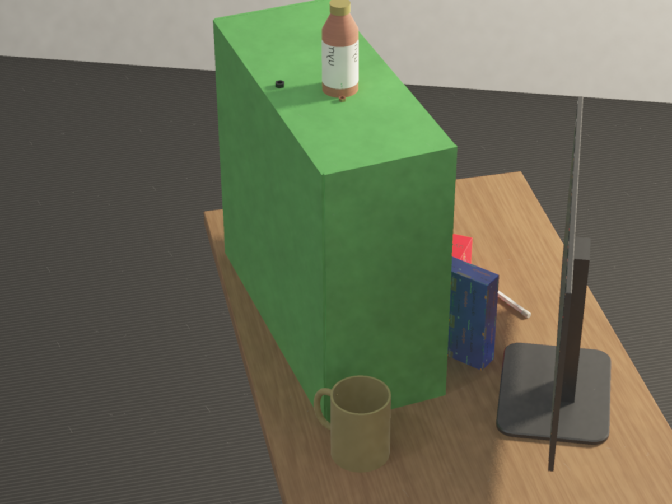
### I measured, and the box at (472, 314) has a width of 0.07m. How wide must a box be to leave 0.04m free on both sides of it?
0.15m

